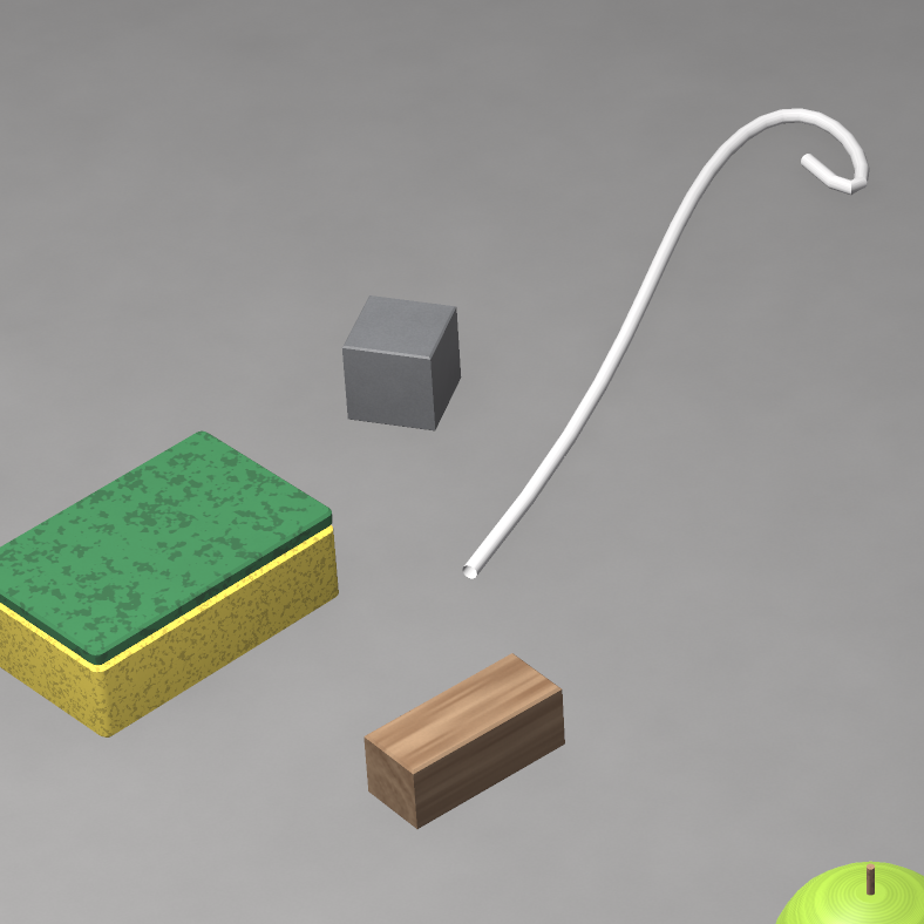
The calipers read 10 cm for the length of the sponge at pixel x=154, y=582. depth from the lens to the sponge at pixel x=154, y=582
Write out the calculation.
True size = 10.0 cm (your figure)
Opposite edges: (6, 670), (303, 492)
Size in the image = sqrt((303 - 6)^2 + (670 - 492)^2) = 346 px
Focal length ≈ 5080 px
Distance = focal length * true size / size in the image = 5080 * 10.0 / 346 = 146.8 cm
